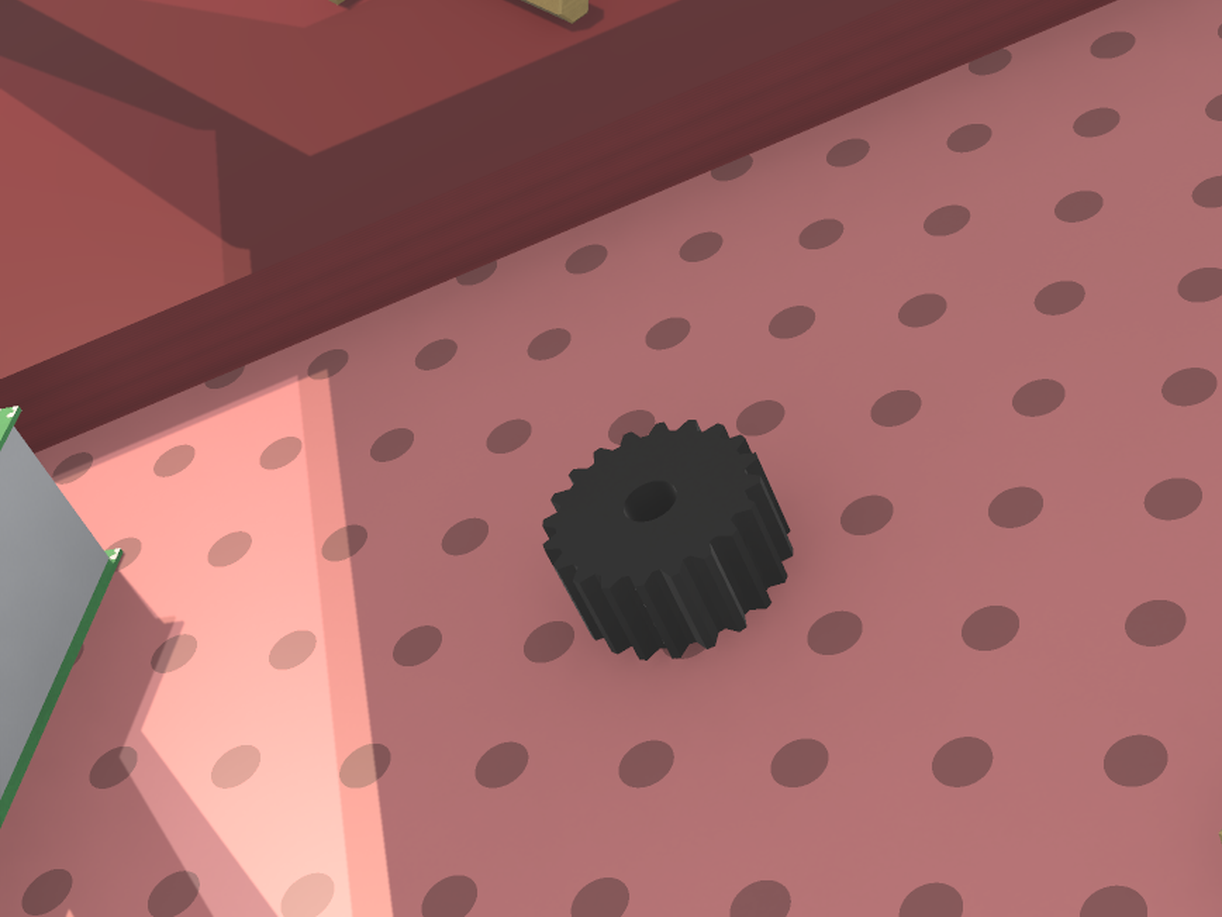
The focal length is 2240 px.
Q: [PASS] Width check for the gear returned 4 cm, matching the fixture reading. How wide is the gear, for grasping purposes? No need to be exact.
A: 4 cm
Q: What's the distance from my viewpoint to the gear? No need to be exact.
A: 38 cm
